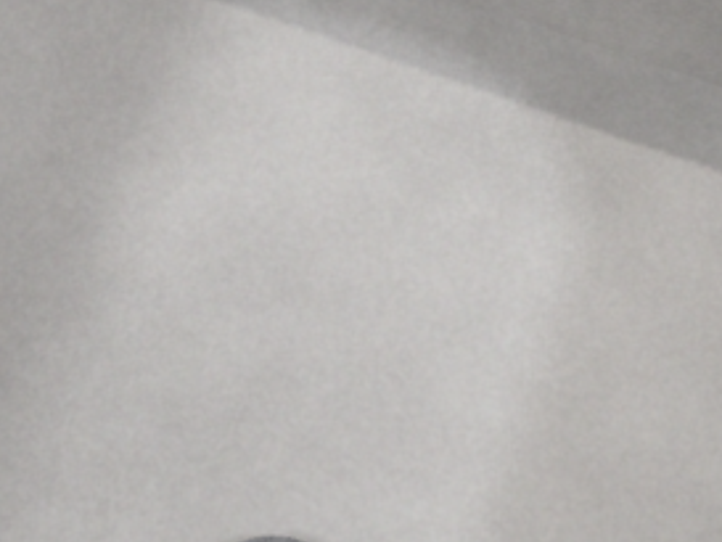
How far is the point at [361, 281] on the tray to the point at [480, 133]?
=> 0.031 m
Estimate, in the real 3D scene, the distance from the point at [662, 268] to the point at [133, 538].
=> 0.087 m
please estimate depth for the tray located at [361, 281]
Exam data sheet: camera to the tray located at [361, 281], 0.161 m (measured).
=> 0.161 m
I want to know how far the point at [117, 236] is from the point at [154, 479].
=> 0.037 m
